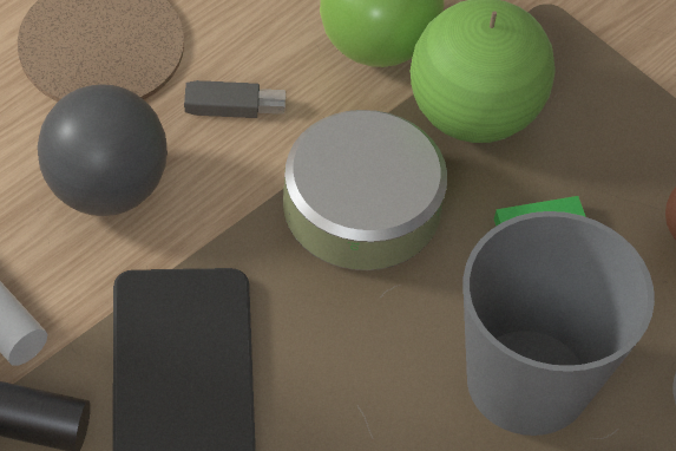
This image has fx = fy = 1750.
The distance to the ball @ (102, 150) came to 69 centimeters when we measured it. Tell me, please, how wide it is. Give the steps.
Depth ≈ 69.0 cm, as given
Opposite edges: (56, 104), (148, 196)
Size in the image = √((148 − 56)² + (196 − 104)²) = 130 px
Physical size = depth × size in the image / focal length = 69.0 × 130 / 1750 = 5.1 cm
